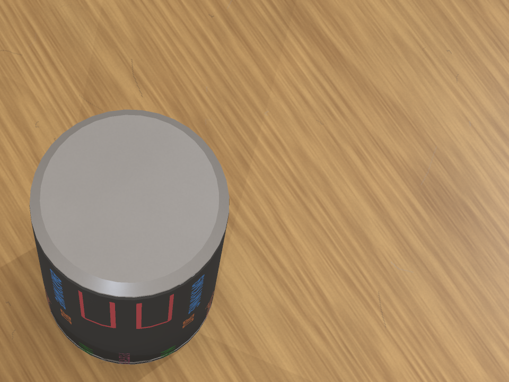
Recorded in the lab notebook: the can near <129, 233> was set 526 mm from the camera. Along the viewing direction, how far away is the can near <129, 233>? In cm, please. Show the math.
Distance from the camera = 52.6 cm (from the question)
There's nothing to calculate: the depth is 52.6 cm.
